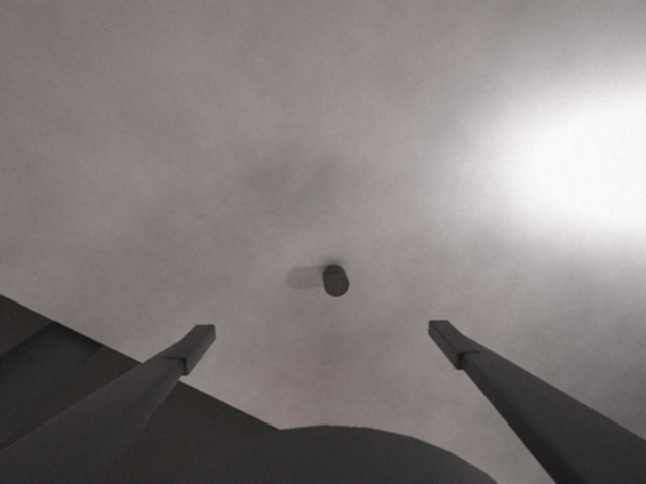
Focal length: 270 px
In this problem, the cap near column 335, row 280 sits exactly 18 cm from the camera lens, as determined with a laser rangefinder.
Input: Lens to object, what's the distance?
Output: 18 cm.
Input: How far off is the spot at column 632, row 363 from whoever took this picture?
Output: About 25 cm.
